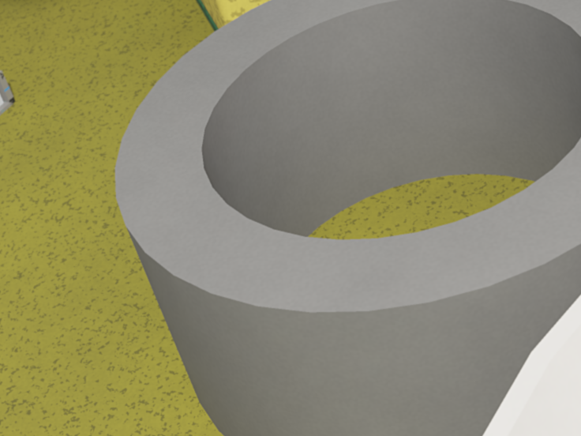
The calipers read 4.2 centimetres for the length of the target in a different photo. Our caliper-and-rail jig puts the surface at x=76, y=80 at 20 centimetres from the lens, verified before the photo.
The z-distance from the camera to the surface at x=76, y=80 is 20 centimetres.
